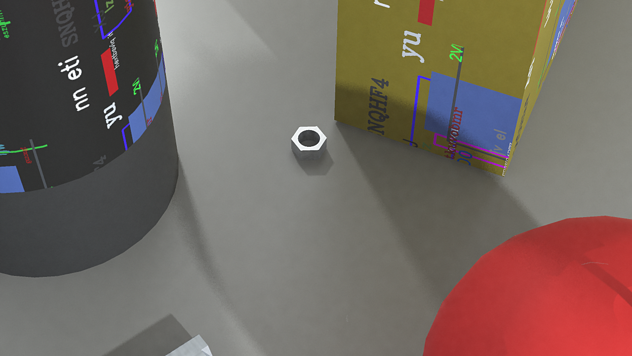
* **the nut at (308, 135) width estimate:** 0.011 m.
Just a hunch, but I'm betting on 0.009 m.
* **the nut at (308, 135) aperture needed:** 0.011 m.
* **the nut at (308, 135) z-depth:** 0.334 m.
